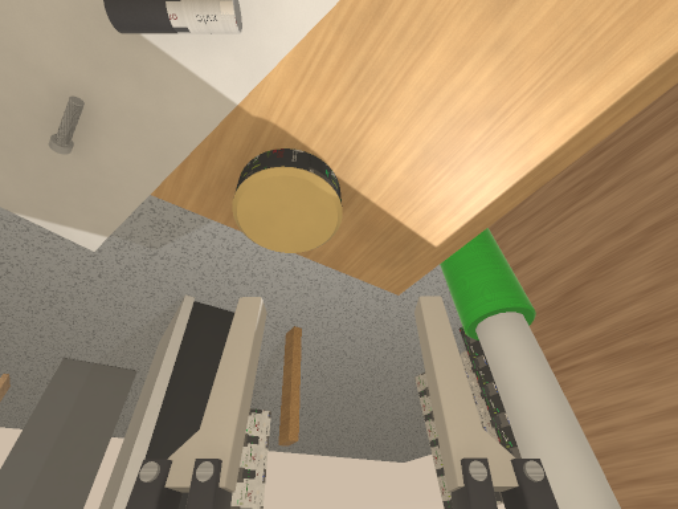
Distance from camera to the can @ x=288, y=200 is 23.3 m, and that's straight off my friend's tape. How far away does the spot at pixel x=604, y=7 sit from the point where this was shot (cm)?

18.7 cm

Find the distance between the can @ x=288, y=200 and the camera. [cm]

23.3 m can't be right. It looks like about 23.3 cm.

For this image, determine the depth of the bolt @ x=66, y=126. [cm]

21 cm

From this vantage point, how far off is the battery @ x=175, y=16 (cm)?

16.4 cm

